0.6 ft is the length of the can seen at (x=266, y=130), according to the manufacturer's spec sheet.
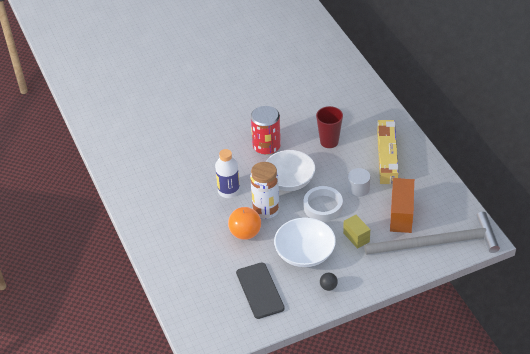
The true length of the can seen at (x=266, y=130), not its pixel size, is 0.6 ft.
